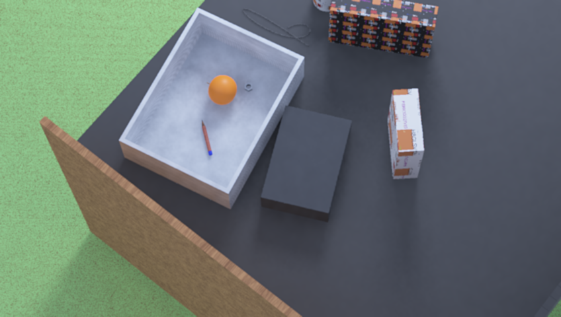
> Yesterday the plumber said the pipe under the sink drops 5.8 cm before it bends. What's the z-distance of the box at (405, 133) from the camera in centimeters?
327
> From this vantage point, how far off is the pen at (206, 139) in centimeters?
346
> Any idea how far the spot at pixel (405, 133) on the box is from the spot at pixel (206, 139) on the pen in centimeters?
52
